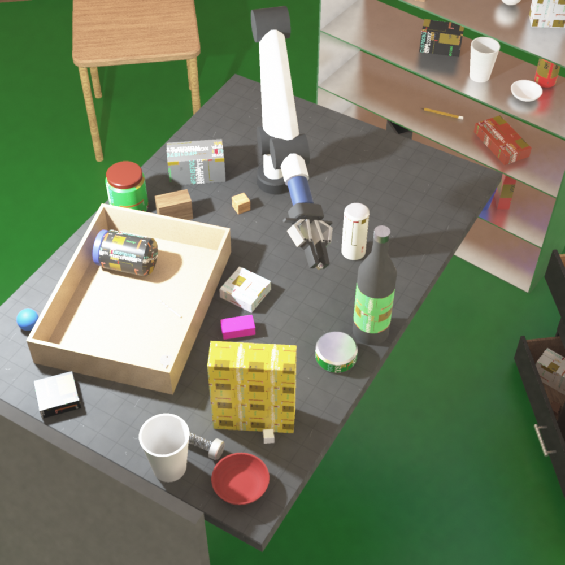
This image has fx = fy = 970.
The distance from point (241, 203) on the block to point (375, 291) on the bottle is 49 cm.
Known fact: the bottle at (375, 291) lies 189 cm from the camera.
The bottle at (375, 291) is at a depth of 189 cm.
